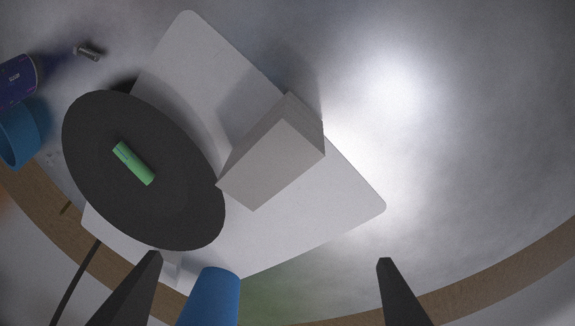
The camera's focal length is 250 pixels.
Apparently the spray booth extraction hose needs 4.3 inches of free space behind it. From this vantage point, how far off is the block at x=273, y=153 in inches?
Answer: 5.8
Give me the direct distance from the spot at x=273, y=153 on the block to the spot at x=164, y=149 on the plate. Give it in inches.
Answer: 4.8
